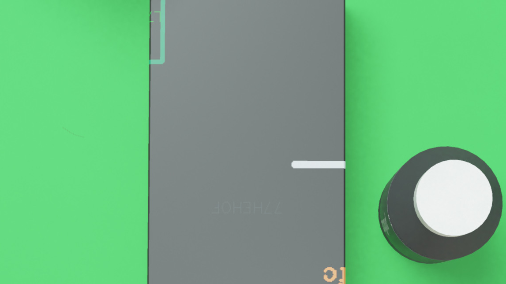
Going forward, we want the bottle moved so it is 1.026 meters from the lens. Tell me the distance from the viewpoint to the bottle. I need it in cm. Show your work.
Physical size ≈ 4.7 cm
Edges: (401, 167), (481, 247)
Size in the image = √((481 - 401)² + (247 - 167)²) = 113 px
Focal length ≈ 1660 px
Distance = focal length × physical size / size in the image = 1660 × 4.7 / 113 = 69.0 cm
